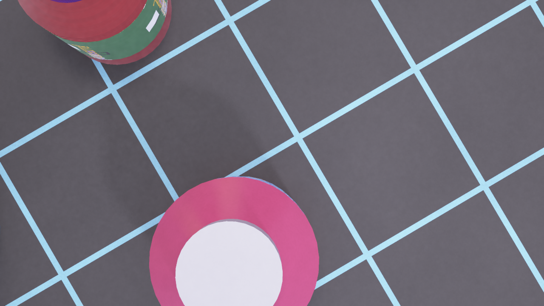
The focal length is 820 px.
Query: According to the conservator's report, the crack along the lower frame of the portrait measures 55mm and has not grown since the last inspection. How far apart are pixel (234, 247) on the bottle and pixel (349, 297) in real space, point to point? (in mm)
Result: Roughly 123mm.
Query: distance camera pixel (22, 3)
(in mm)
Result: About 272mm.
